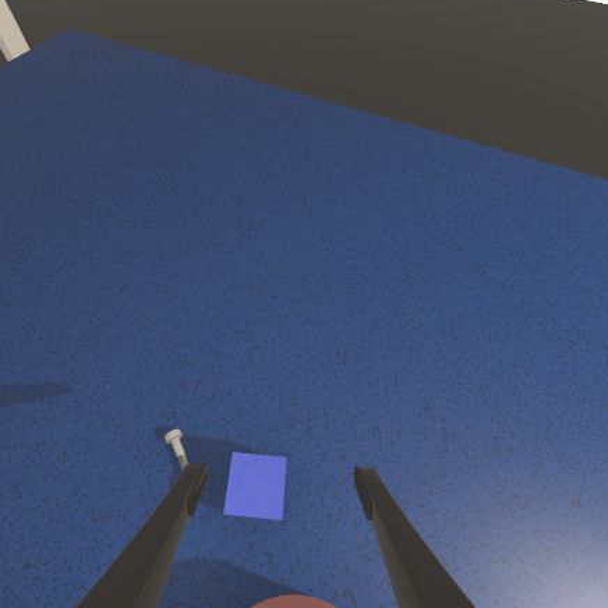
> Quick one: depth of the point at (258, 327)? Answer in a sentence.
It's roughly 30.1 cm from the lens.
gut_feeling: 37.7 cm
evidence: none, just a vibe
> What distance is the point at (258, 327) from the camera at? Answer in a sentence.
It's 30.1 cm away.
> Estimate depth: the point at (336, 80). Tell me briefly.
About 220.6 cm.
